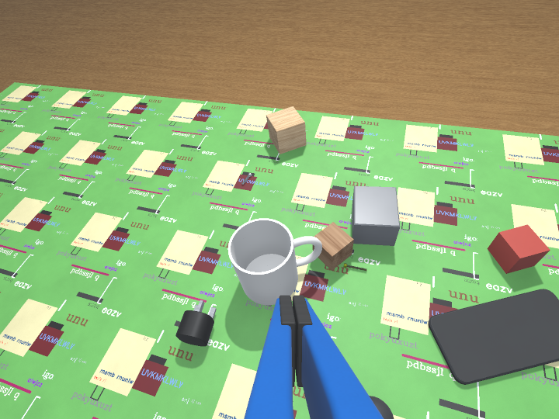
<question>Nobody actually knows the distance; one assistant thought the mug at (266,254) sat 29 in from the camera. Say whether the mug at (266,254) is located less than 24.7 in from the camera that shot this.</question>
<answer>Yes.</answer>
